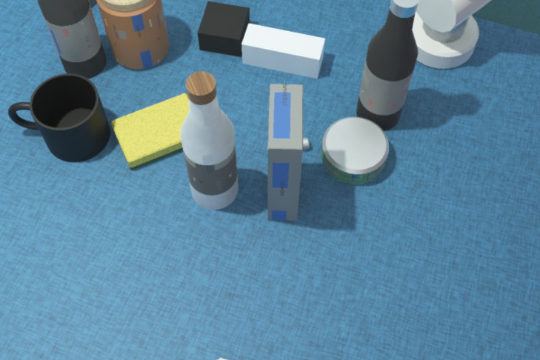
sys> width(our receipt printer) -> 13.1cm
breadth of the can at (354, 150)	8.4cm.
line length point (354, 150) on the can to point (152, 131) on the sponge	26.2cm.
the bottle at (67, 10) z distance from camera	90.2cm.
